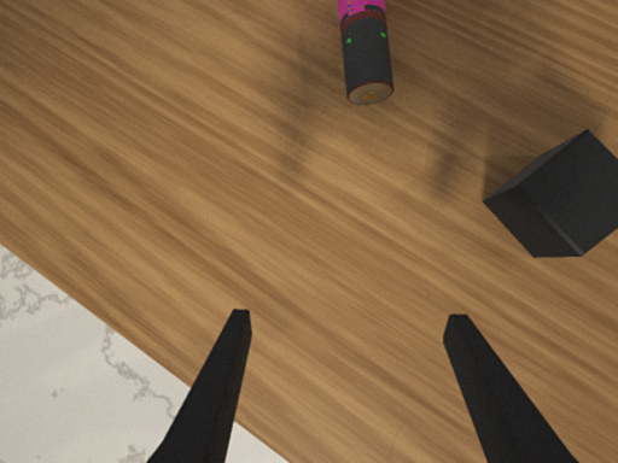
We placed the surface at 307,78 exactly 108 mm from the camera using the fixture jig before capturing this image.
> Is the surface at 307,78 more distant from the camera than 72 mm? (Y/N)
Y
